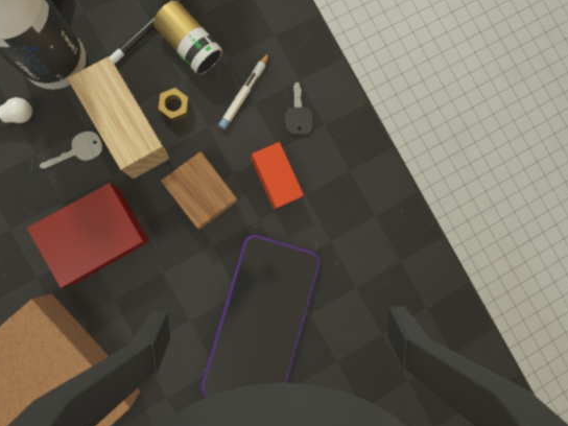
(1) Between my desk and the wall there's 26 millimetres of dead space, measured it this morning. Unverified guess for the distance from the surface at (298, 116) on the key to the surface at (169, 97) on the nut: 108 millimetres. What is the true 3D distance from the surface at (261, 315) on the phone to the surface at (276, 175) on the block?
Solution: roughly 132 millimetres
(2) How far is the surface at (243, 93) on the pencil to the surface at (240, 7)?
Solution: roughly 91 millimetres
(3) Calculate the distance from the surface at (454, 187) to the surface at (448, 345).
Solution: roughly 998 millimetres
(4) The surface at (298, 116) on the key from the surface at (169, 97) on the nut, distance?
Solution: roughly 126 millimetres
